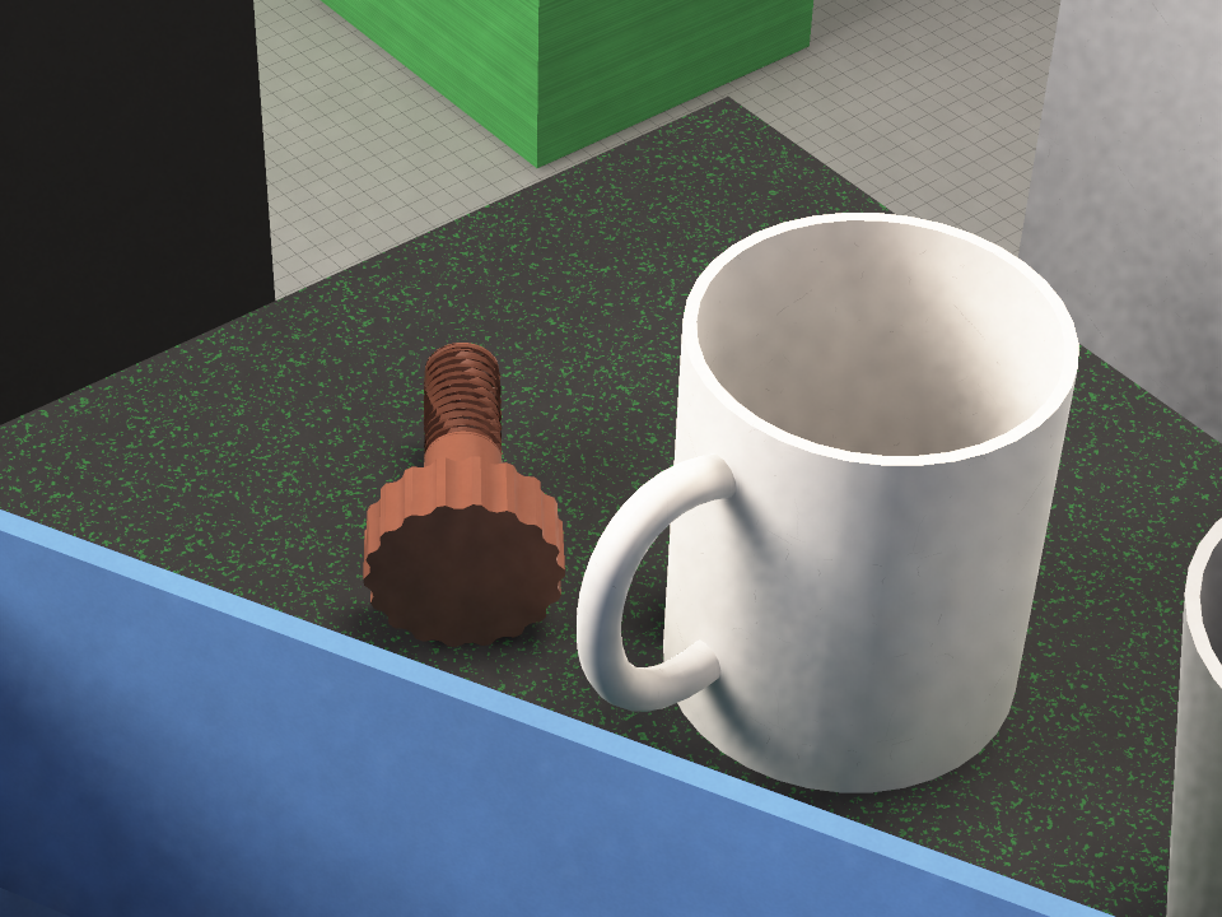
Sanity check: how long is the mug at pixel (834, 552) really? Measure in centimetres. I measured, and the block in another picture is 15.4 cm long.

13.4 cm

